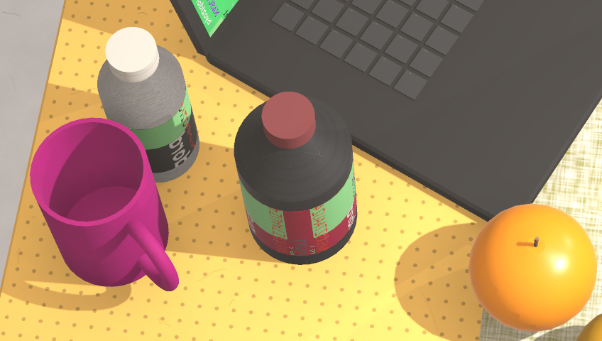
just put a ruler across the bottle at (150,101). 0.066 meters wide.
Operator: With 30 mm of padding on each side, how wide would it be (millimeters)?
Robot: Going by the figure you gave, it's 126 mm.
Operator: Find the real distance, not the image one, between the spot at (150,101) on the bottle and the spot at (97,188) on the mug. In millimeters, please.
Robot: 139 mm
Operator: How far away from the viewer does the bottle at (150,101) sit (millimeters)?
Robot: That's 1453 mm.
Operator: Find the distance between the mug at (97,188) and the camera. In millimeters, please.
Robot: 1563 mm.
